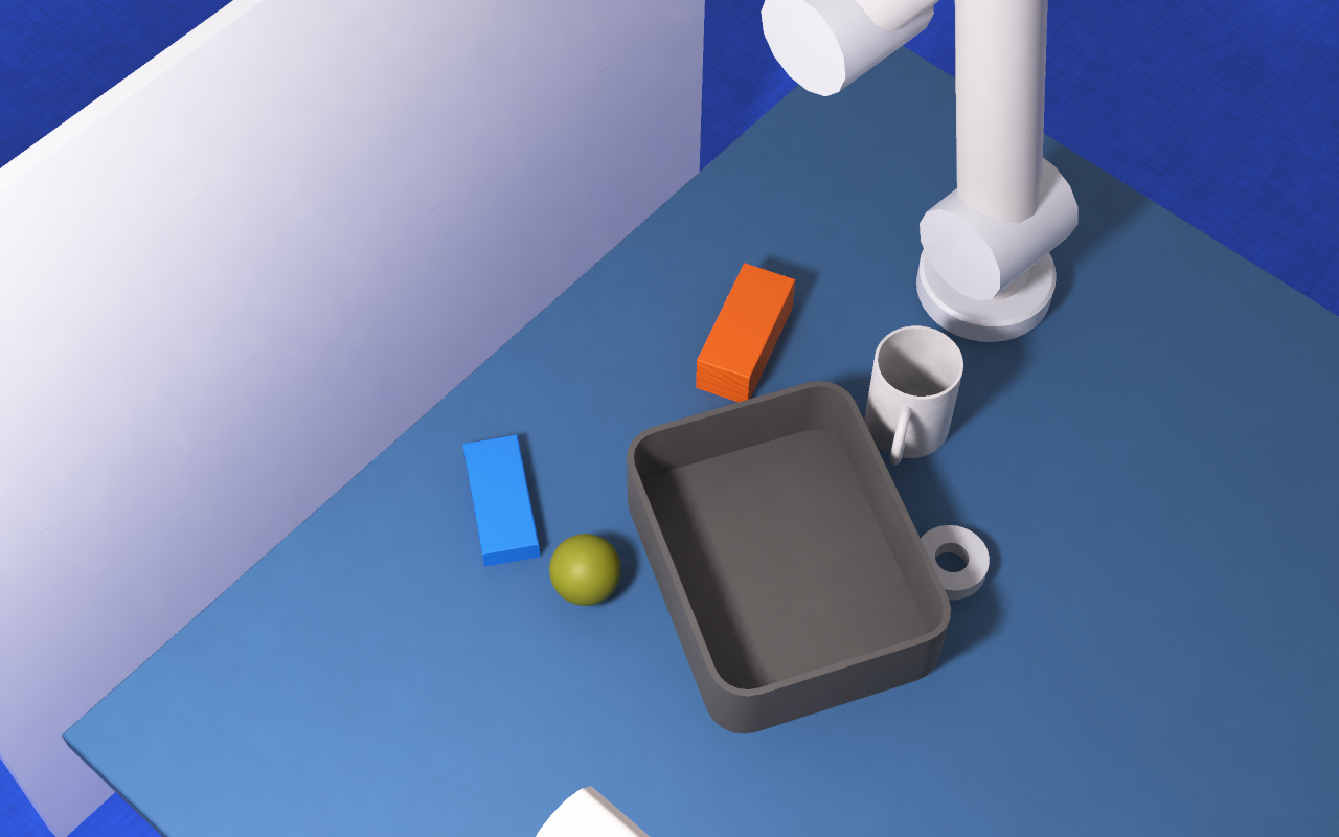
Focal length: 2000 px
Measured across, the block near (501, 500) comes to 0.05 meters.
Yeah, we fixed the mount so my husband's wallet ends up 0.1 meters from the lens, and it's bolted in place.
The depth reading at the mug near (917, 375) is 1.98 meters.
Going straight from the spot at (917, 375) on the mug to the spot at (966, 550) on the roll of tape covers 0.2 meters.
